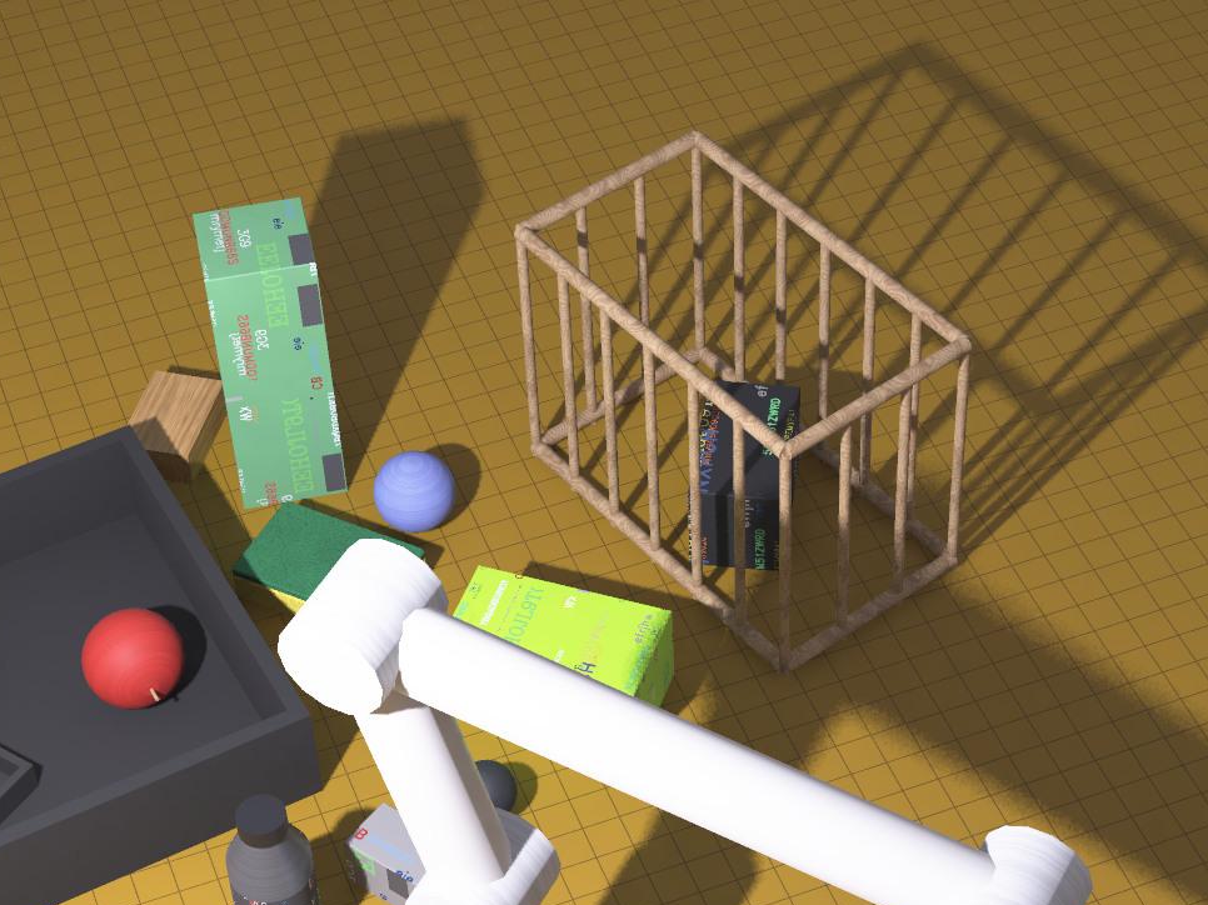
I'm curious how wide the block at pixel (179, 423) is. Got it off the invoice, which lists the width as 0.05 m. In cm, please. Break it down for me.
Actual size: about 5.0 cm (as stated)
There's nothing to calculate: the width is 5.0 cm.
